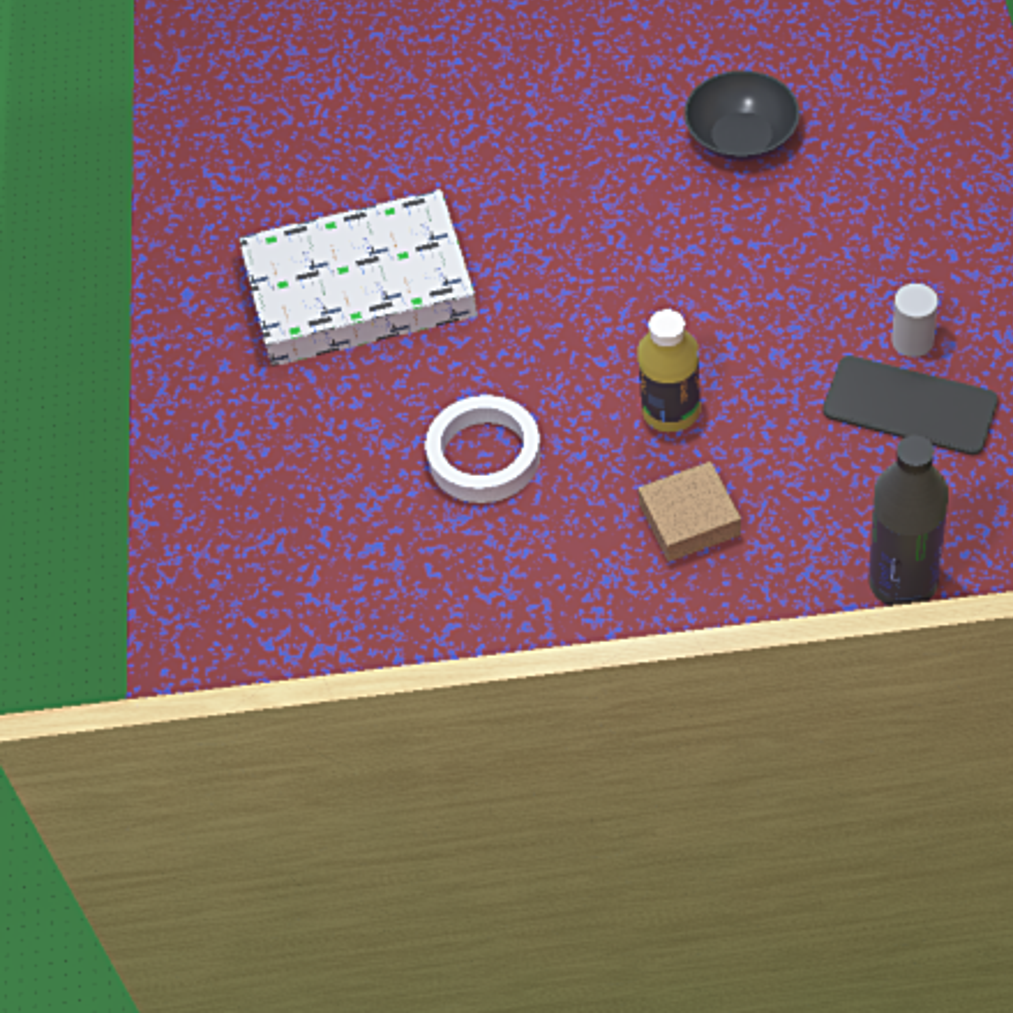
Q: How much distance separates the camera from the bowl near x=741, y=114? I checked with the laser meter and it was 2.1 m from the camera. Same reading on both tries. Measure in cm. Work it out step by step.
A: Depth = 210.0 cm (as stated)
No estimate is needed, so the answer is 210.0 cm.
